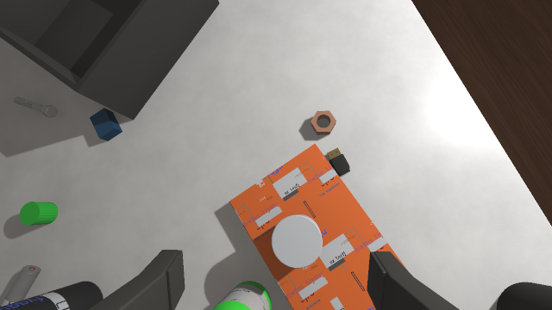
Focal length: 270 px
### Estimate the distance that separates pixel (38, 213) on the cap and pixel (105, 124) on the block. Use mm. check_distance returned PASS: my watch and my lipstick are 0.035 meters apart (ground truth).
133 mm.

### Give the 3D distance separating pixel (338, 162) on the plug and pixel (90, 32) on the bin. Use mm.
410 mm.

